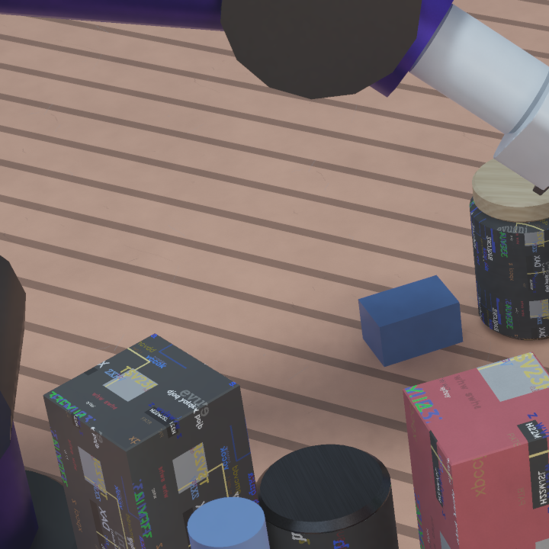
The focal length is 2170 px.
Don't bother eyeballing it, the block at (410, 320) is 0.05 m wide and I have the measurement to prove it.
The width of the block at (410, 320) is 0.05 m.
